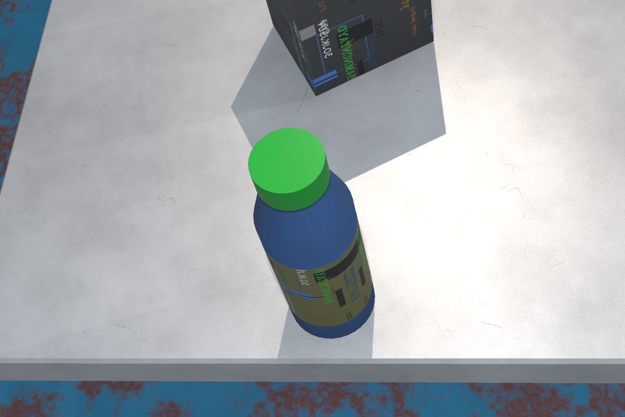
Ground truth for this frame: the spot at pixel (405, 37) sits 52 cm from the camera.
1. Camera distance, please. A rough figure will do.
52 cm
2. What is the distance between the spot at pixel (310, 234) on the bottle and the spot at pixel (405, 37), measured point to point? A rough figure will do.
19 cm
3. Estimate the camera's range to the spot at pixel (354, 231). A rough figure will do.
39 cm
